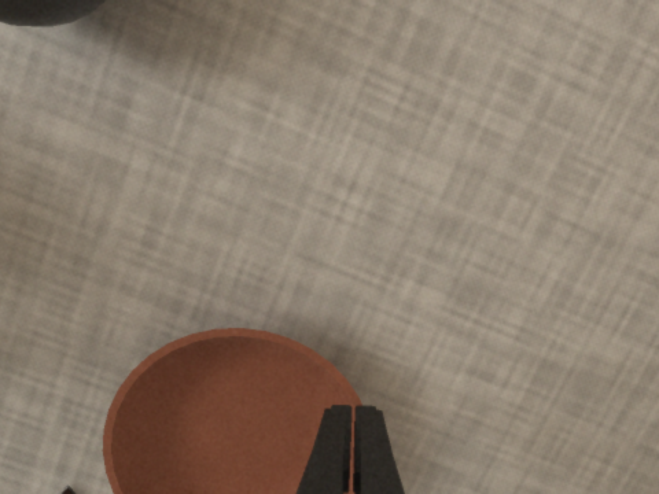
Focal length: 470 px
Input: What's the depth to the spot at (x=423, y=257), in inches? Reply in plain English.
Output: The camera is 7 inches from the spot at (x=423, y=257).
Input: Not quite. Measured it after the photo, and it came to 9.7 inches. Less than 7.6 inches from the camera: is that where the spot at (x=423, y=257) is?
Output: No.
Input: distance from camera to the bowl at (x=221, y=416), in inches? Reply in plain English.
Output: 10.3 inches.
